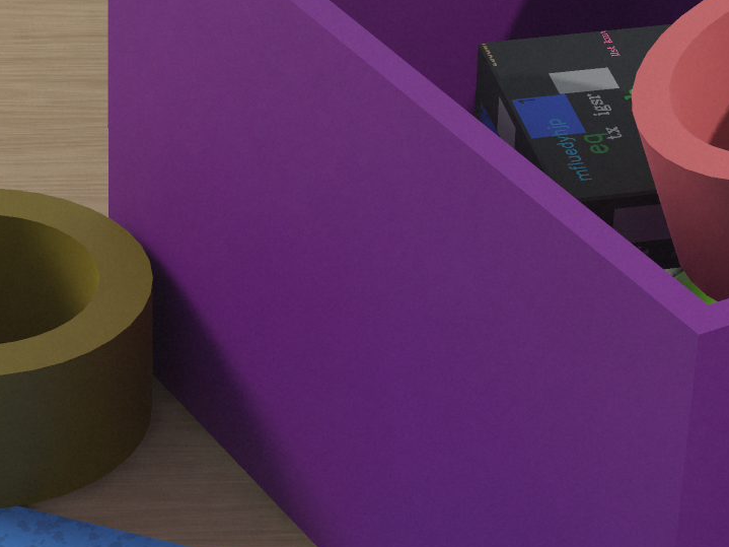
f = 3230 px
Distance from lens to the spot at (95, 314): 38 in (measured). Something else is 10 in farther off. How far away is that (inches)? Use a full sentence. It works out to 48 in.
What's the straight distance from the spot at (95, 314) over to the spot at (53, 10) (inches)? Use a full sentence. Measured in 3D, the distance from the spot at (95, 314) to the spot at (53, 10) is 11.7 in.
